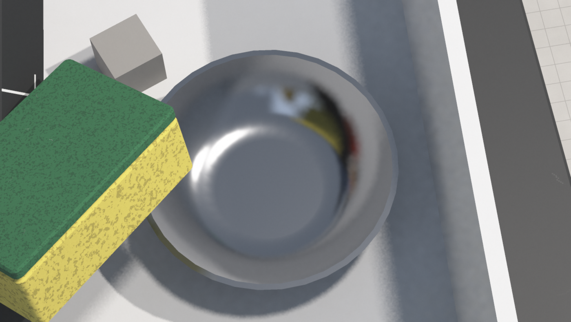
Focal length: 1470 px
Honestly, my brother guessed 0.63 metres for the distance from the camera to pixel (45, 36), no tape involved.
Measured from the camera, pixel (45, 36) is 0.807 metres away.
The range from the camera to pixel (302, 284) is 0.71 metres.
